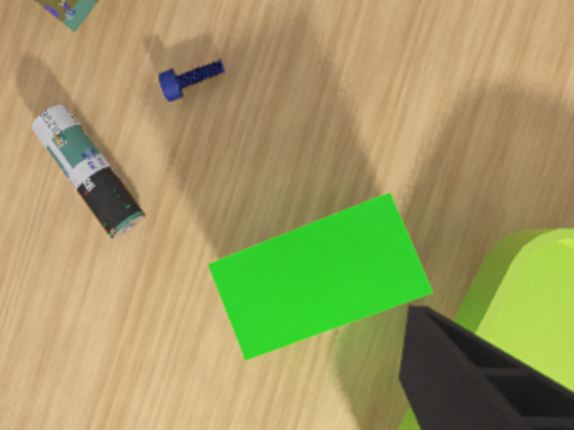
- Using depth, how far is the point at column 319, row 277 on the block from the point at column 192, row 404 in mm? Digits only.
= 108
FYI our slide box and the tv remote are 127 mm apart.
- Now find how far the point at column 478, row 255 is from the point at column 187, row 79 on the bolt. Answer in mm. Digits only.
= 161
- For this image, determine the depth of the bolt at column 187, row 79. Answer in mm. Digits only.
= 312
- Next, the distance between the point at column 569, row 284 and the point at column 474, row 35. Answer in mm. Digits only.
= 121
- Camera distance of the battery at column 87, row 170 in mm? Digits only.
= 303
